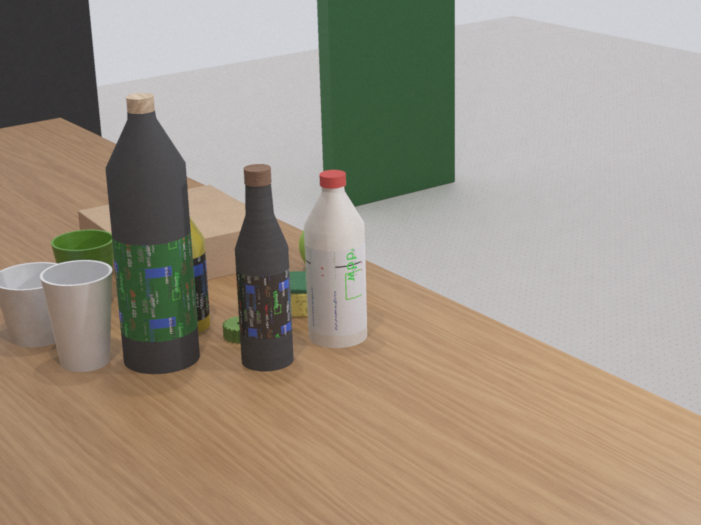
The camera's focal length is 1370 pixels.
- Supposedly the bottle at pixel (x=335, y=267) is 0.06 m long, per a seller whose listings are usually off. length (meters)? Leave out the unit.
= 0.21
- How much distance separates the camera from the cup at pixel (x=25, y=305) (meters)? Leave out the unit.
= 1.6
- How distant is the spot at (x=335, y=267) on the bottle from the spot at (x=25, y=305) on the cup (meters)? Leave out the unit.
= 0.37
